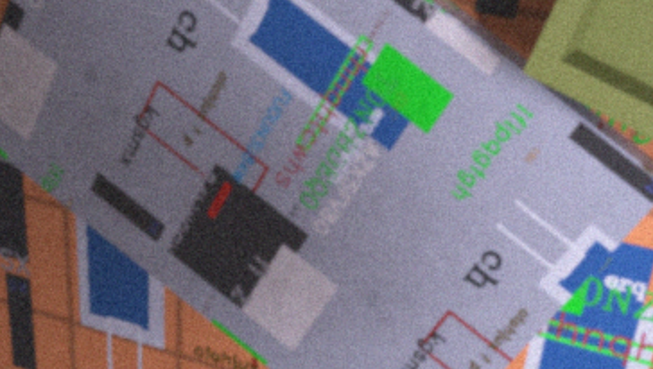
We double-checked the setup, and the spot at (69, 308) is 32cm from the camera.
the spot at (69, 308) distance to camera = 32cm.
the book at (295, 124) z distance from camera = 22.3cm.
